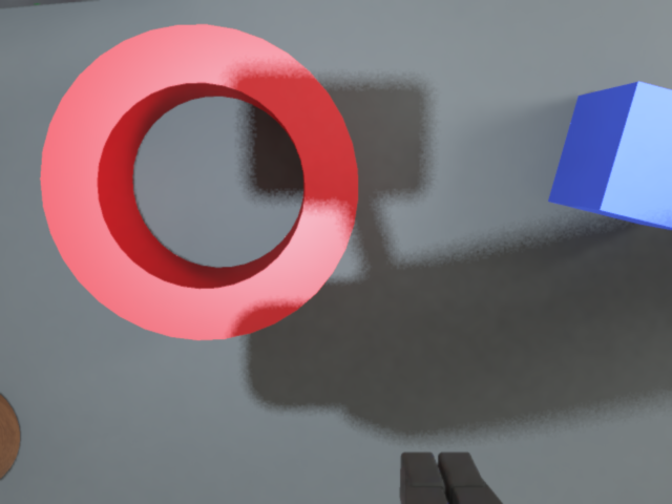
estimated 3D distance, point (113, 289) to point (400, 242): 12.6 centimetres
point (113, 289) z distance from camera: 22.6 centimetres
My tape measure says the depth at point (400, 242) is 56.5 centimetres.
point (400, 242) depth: 56.5 centimetres
